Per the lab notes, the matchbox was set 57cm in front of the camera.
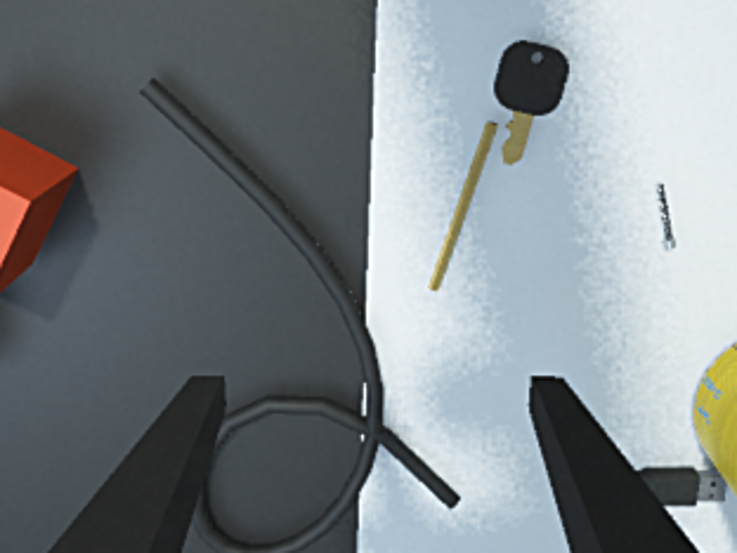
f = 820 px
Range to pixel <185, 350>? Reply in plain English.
Pixel <185, 350> sits 31.1cm from the camera.
